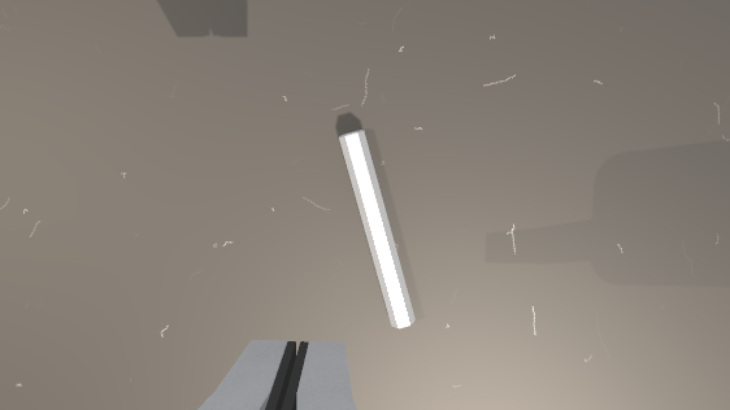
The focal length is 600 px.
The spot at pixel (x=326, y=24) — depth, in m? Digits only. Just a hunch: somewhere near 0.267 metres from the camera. 0.22
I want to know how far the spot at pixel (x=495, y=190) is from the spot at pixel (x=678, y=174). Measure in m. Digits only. 0.069
